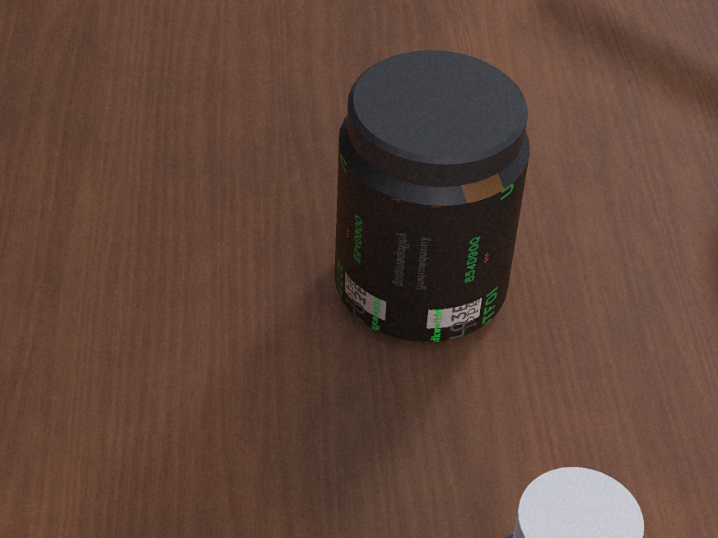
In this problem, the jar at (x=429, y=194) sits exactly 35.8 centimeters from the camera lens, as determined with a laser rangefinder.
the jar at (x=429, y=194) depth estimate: 35.8 centimeters
